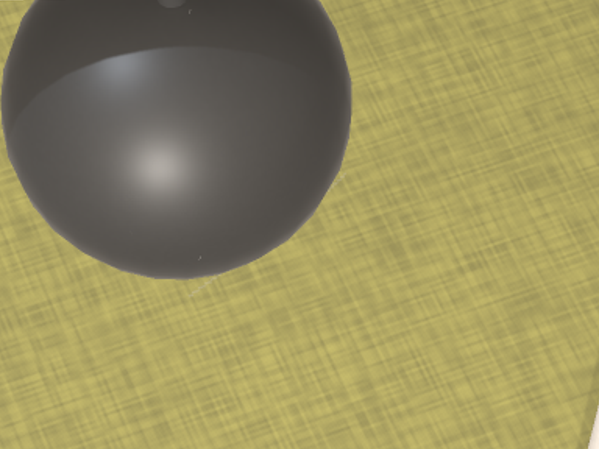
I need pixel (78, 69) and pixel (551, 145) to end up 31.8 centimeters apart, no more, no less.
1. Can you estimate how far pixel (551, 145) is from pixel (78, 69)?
Looks like 44.8 centimeters.
